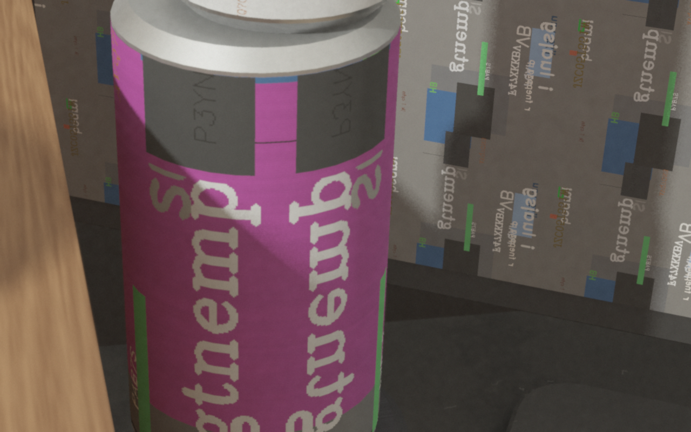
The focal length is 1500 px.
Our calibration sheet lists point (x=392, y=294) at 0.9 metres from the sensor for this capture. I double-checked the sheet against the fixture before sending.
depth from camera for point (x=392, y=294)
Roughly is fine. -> 0.9 metres
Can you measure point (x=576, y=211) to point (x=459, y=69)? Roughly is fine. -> 0.06 metres
